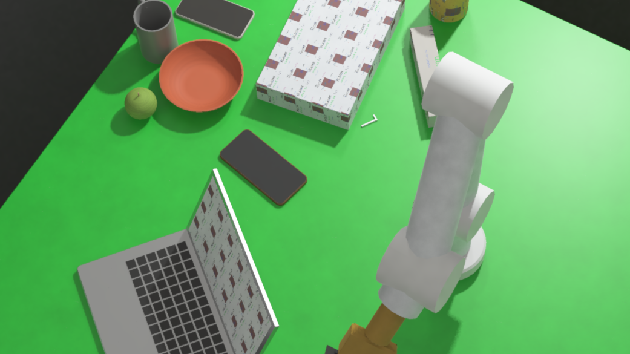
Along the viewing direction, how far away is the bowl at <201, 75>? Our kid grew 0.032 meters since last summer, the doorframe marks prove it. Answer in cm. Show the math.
Actual span: about 15.5 cm
Endpoints: (159, 75), (242, 75)
Span in the image = 242 - 159 = 83 px
Focal length: about 1710 px
Depth = focal length * actual span / span in the image = 1710 * 15.5 / 83 = 319.3 cm
